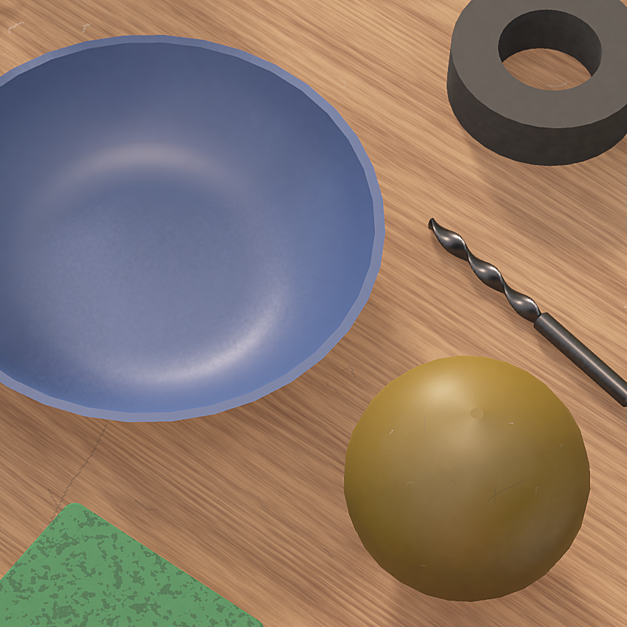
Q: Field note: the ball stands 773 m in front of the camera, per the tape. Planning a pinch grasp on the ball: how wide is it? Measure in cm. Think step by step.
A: 773 m can't be right, so I'll go by the picture.
Depth: about 77.3 cm
Endpoints: (379, 392), (553, 566)
Apparent span = sqrt((553 - 379)^2 + (566 - 392)^2) = 246 px
Focal length: about 2890 px
Real span = depth * apparent span / focal length = 77.3 * 246 / 2890 = 6.6 cm
